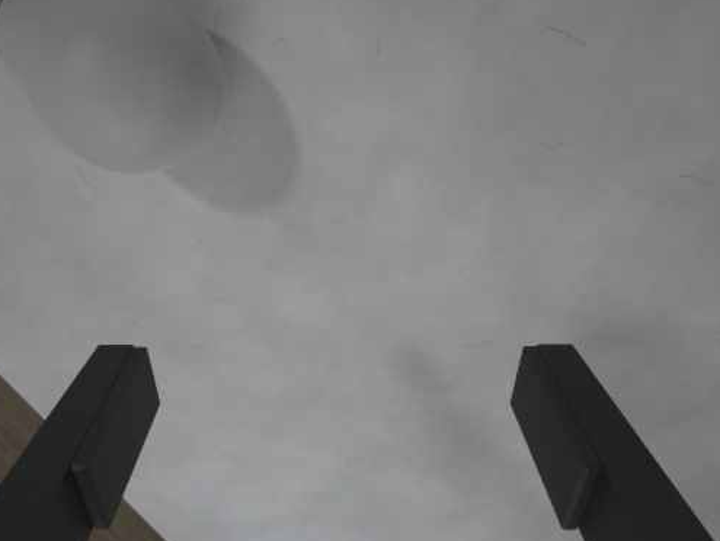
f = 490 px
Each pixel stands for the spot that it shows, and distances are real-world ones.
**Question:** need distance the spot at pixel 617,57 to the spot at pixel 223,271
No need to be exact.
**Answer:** 7 inches.

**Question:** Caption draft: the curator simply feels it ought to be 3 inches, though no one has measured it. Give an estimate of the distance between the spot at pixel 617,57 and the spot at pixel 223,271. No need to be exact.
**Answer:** 7 inches.

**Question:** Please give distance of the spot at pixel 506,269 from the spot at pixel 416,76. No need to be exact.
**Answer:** 3 inches.

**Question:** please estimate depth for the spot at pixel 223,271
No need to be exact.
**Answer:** 8 inches.

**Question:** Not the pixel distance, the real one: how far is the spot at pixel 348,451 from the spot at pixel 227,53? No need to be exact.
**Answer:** 8 inches.

